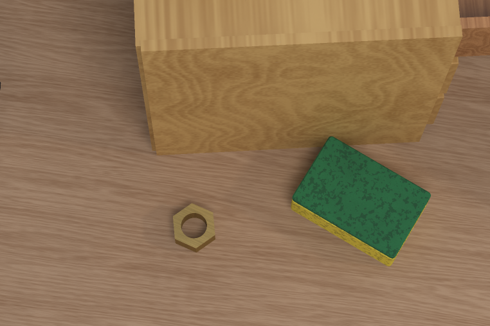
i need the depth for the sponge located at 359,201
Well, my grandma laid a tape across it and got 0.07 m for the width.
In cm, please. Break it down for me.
Actual size: about 7.0 cm, as given
Edges: (338, 236), (380, 164)
Size in the image = sqrt((380 - 338)^2 + (236 - 164)^2) = 83 px
Focal length: about 1660 px
Distance = focal length * actual size / size in the image = 1660 * 7.0 / 83 = 140.0 cm
